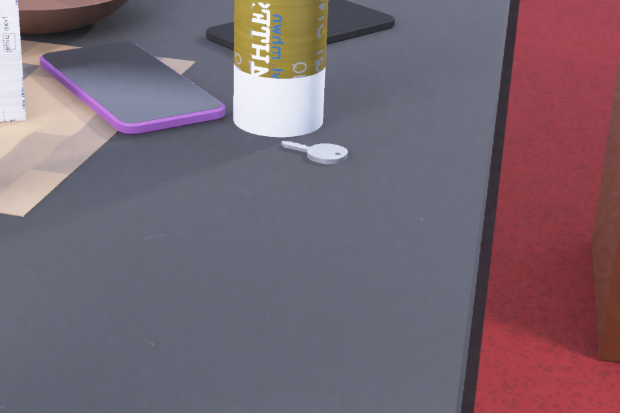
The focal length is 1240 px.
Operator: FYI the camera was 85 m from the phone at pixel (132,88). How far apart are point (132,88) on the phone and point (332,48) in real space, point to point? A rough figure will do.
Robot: 19 cm
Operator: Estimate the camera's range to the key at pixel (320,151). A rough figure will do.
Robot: 77 cm
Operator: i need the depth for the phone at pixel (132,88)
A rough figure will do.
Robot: Roughly 85 cm. The 85 m figure must have the wrong number or unit.
